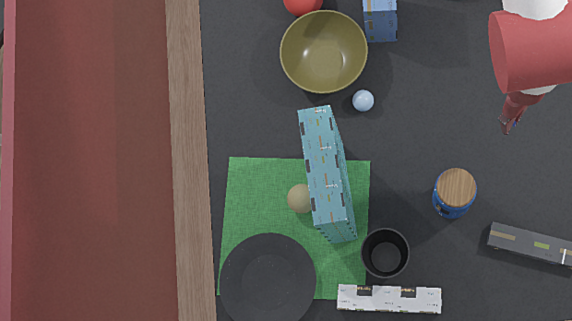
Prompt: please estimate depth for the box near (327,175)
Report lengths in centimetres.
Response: 123

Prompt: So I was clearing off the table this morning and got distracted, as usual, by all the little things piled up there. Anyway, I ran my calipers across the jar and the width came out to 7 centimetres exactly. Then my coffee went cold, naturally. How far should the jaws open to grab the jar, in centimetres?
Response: 7

